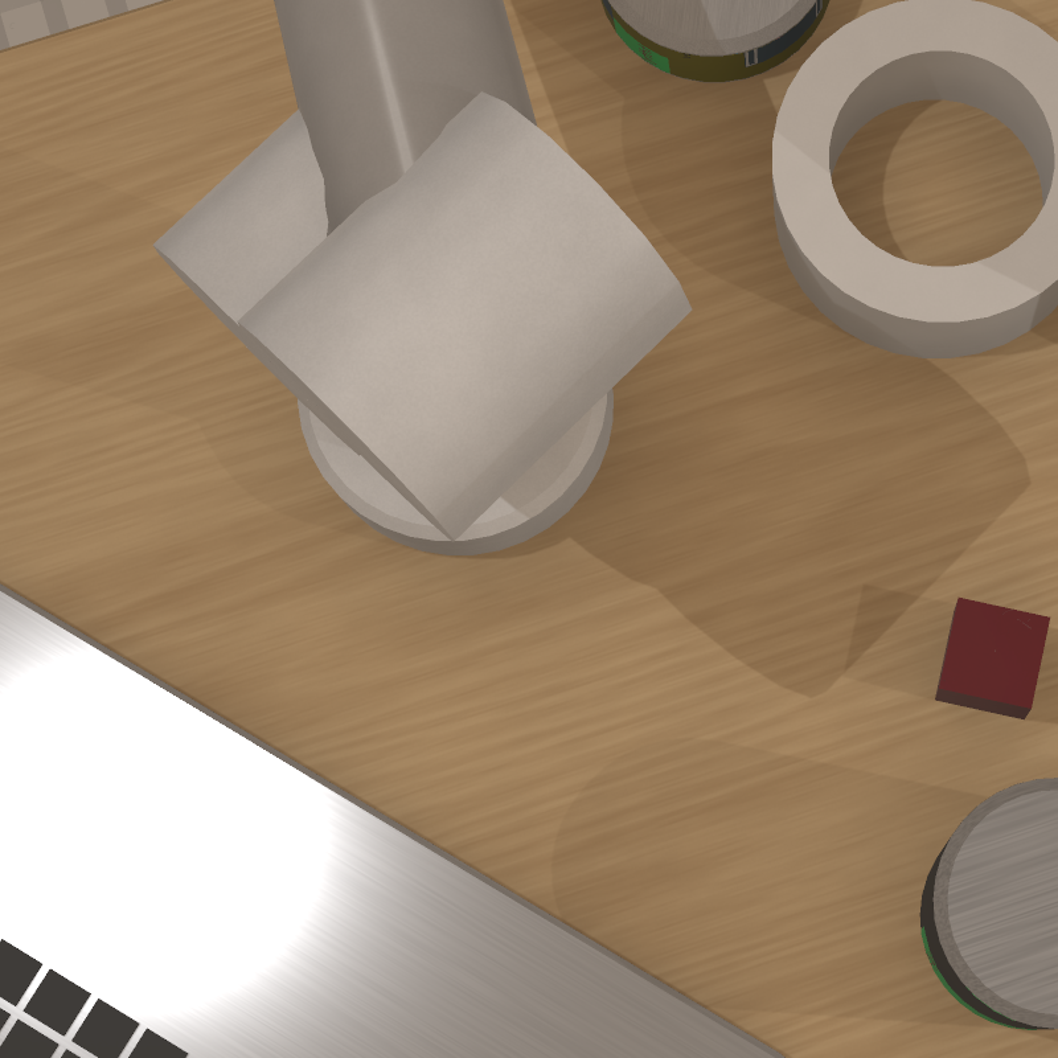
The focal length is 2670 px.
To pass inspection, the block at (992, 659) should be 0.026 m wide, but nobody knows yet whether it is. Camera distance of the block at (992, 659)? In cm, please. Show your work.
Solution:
Real size ≈ 3.1 cm
Edge pixels: (945, 648), (1038, 668)
Size in pixels = √((1038 − 945)² + (668 − 648)²) = 95 px
Distance = focal length × real size / size in pixels = 2670 × 3.1 / 95 = 87.1 cm
